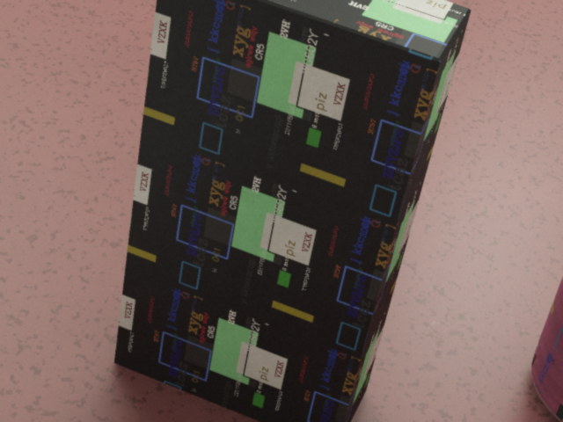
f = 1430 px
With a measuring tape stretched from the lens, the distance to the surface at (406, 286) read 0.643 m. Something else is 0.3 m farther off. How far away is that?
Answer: That would be 0.943 m.
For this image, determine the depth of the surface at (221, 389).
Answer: In camera coordinates, the surface at (221, 389) has a depth of 0.562 m.
